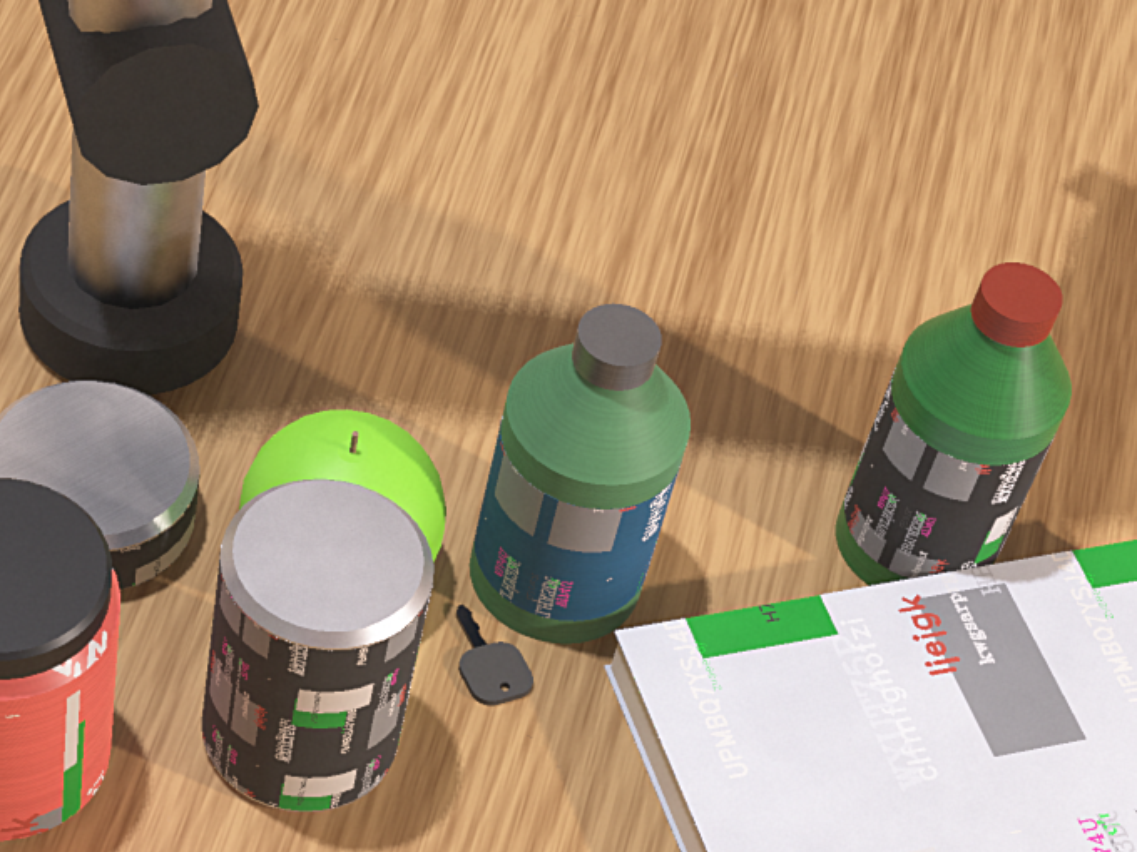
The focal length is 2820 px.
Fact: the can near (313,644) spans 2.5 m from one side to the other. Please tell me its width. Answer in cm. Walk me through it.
2.5 m can't be right, so I'll go by the picture.
Distance ≈ 97.8 cm
Opposite edges: (211, 633), (415, 657)
Size in pixels = √((415 − 211)² + (657 − 633)²) = 205 px
Actual size = distance × size in pixels ÷ focal length = 97.8 × 205 ÷ 2820 = 7.1 cm
